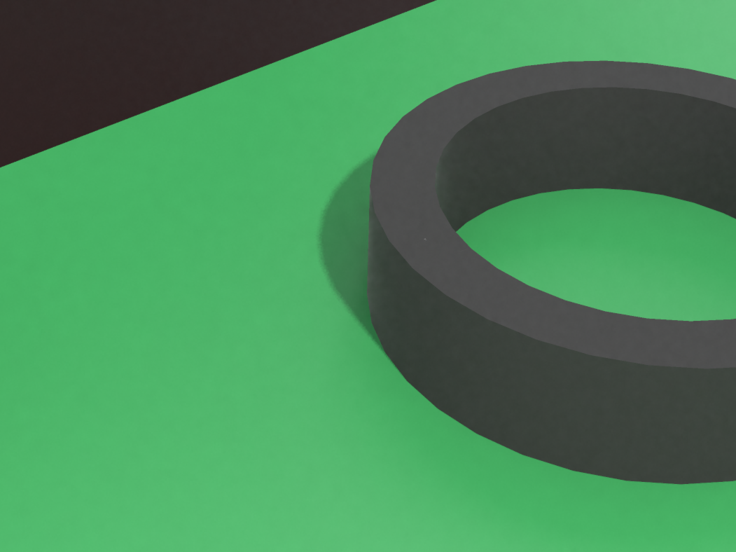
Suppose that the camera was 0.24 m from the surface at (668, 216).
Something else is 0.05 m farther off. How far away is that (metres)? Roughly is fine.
0.29
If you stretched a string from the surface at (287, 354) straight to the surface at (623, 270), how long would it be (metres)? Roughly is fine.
0.06
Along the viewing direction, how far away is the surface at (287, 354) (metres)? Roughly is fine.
0.21
